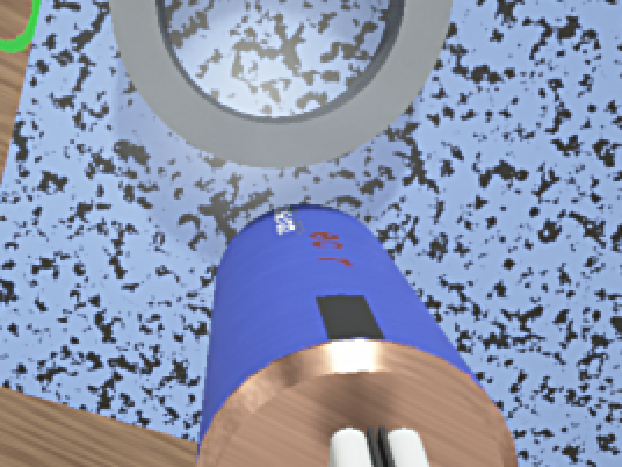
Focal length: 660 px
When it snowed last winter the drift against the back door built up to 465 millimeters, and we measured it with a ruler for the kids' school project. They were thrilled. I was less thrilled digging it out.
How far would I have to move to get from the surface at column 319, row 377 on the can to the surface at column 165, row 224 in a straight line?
129 millimeters
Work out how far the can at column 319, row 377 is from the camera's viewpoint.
127 millimeters
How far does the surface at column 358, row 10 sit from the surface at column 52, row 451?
208 millimeters
